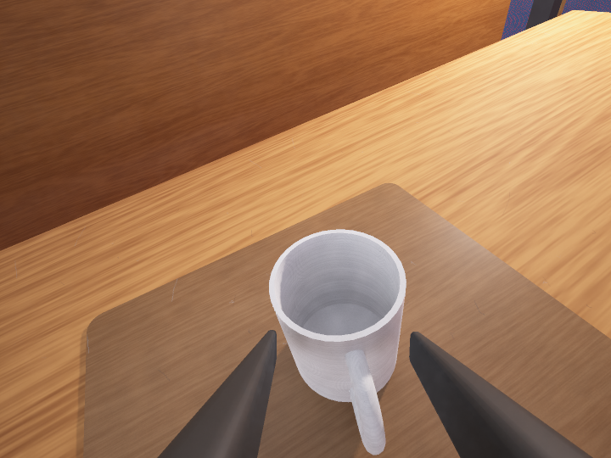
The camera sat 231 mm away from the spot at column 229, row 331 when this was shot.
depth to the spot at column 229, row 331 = 231 mm.
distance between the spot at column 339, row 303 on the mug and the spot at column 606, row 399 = 154 mm.
